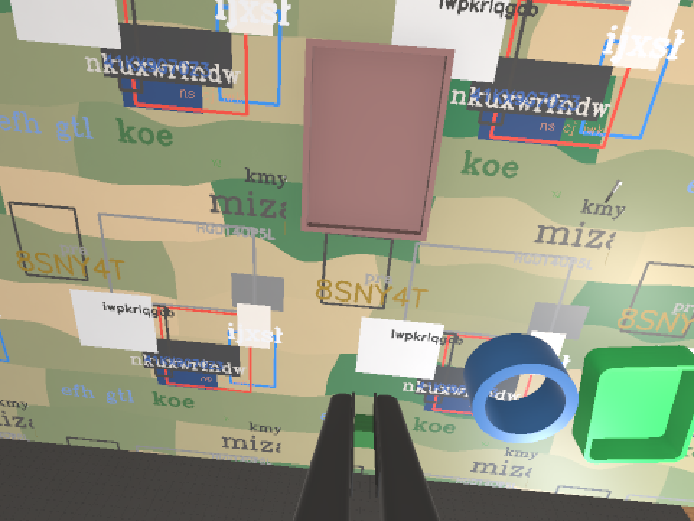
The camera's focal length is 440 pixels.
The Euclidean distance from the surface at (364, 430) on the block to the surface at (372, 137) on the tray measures 12.2 inches.
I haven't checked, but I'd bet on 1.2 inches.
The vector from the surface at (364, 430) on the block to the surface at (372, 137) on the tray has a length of 12.2 inches.
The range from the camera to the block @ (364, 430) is 19.1 inches.
